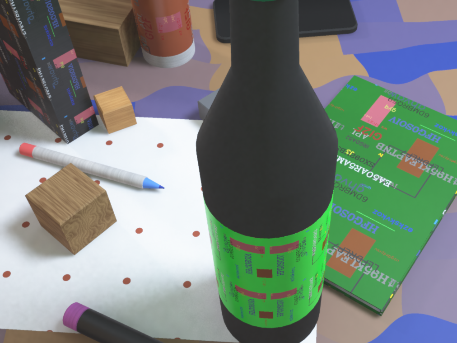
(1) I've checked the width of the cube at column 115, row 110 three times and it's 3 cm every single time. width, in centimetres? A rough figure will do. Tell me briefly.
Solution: 3 cm wide.
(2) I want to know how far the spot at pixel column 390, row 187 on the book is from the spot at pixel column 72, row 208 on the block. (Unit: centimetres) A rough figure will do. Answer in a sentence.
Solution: It comes to 26 cm.
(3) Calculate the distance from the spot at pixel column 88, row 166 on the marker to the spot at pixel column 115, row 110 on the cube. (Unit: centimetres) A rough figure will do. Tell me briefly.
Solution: 6 cm
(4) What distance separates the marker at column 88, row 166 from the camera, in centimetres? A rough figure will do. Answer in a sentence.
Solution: The depth is 54 cm.
